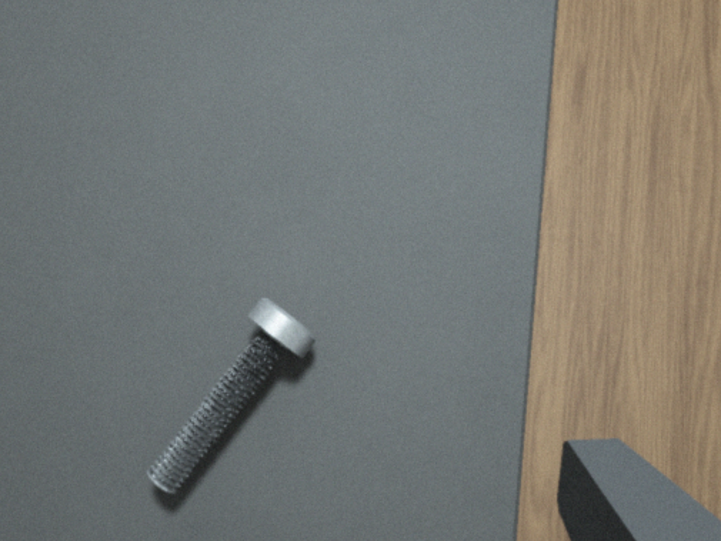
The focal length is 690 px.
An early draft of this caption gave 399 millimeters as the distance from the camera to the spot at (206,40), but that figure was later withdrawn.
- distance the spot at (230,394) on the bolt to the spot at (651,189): 1012 millimeters
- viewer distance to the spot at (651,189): 1139 millimeters
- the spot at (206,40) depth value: 353 millimeters
